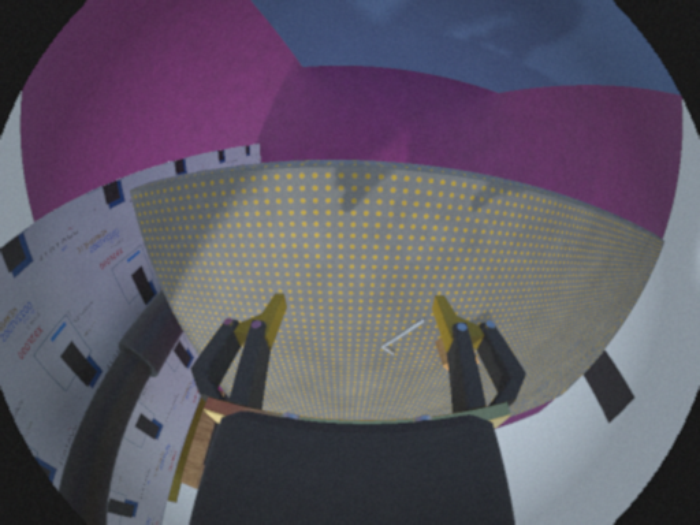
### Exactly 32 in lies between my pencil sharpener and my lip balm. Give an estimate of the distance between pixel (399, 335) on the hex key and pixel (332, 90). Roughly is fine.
Estimated: 38 in.

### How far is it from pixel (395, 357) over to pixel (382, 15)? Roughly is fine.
Somewhere around 27 in.

